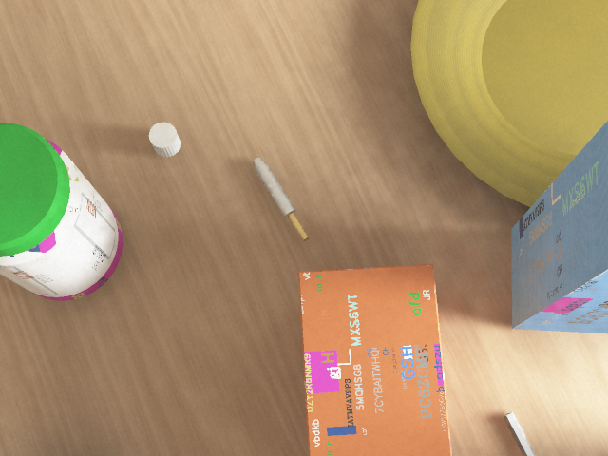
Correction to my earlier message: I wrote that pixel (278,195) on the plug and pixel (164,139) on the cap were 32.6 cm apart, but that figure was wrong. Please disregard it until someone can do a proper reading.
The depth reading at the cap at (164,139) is 49 cm.
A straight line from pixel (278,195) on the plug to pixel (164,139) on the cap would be 7.2 cm long.
